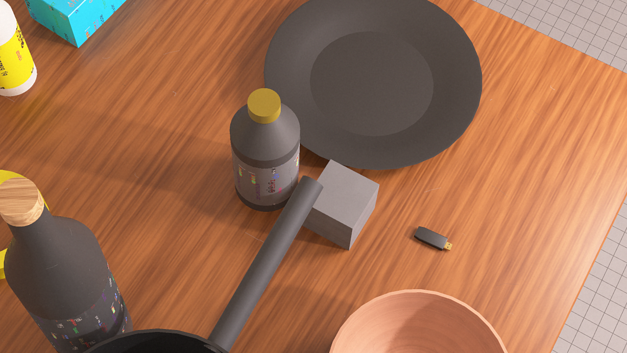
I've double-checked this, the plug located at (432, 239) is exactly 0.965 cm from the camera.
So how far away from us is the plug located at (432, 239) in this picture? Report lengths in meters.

0.965 cm can't be right. It looks like about 0.965 m.

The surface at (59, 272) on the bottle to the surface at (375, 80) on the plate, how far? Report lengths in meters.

They're about 0.463 m apart.

